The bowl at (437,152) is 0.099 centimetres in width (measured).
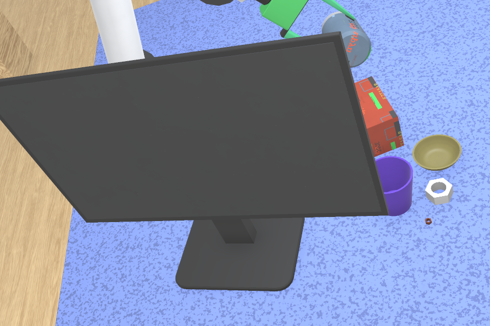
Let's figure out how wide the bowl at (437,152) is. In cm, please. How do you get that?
0.099 centimetres can't be right, so I'll go by the picture.
Depth: about 108.4 cm
Opposite edges: (412, 152), (461, 152)
Apparent size = 461 - 412 = 49 px
Focal length: about 620 px
Actual size = depth * apparent size / focal length = 108.4 * 49 / 620 = 8.6 cm
